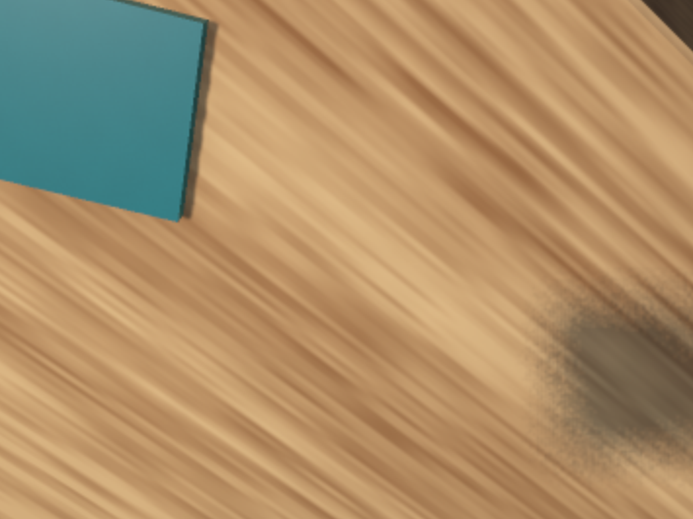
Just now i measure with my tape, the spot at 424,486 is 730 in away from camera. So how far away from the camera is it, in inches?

I think there's been a mix-up: it looks like 10.4 in, not 730 in.

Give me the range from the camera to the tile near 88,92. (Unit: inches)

8.8 in.

